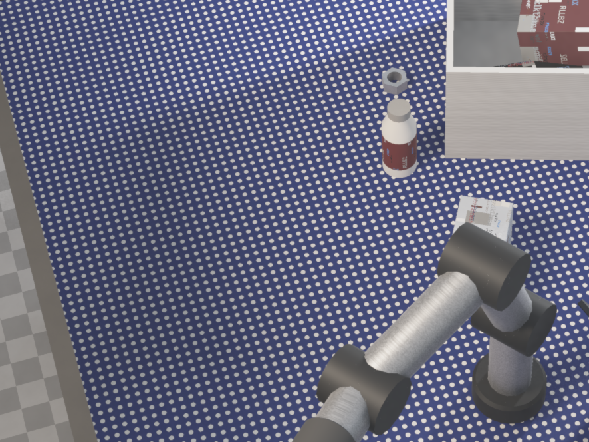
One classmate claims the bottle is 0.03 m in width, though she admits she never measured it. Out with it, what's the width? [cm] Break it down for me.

Distance ≈ 234.0 cm
Endpoints: (381, 138), (416, 138)
Span in pixels = 416 - 381 = 35 px
Focal length ≈ 1810 px
Physical span = distance · span in pixels / focal length = 234.0 · 35 / 1810 = 4.5 cm
